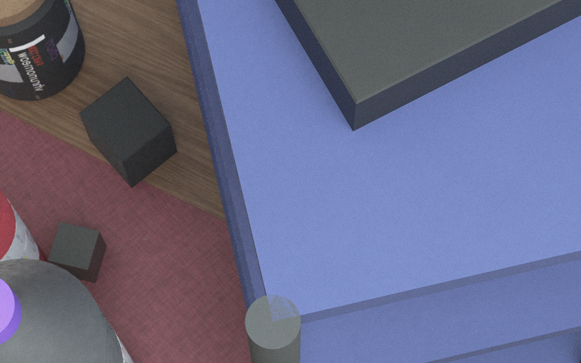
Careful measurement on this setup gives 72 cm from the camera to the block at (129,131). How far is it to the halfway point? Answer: 36 cm.
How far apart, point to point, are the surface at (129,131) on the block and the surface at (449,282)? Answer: ~39.6 cm.
